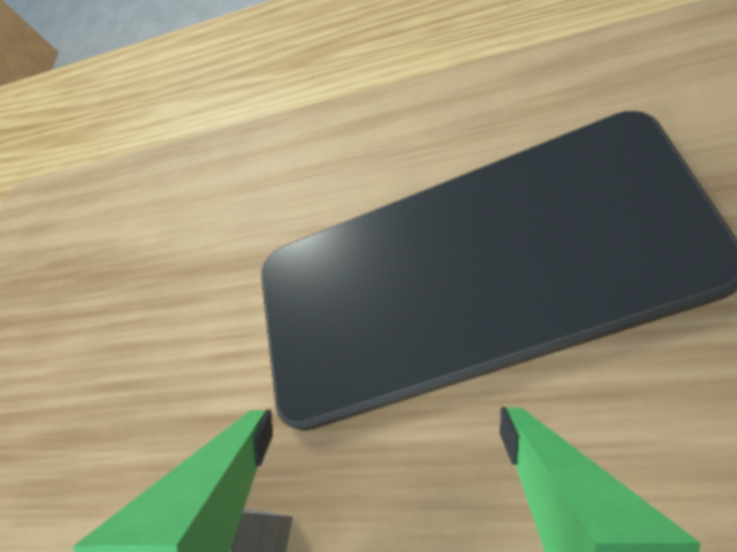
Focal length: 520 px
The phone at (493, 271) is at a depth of 180 millimetres.
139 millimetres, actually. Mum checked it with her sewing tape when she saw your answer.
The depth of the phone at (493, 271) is 139 millimetres.
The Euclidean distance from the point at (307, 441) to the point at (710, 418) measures 98 millimetres.
